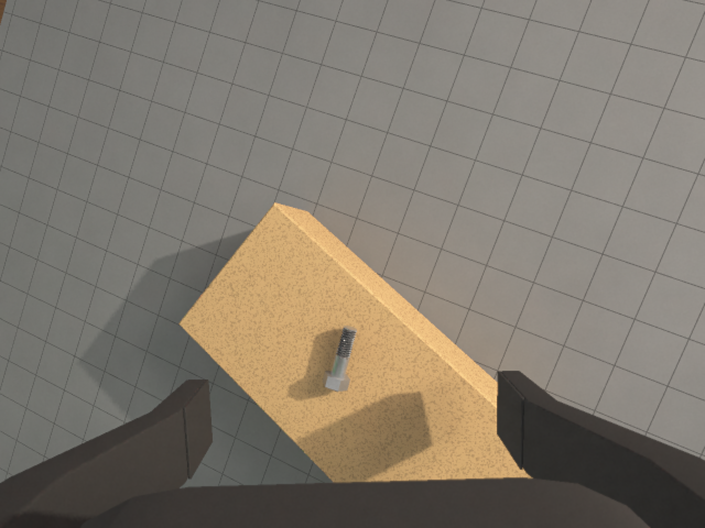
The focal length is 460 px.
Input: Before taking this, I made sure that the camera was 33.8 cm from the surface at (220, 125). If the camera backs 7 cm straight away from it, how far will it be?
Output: 40.8 cm
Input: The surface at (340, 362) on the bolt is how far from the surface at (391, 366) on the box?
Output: 2.8 cm
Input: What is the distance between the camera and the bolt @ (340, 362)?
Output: 24.6 cm
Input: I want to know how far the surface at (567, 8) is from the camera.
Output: 28.1 cm
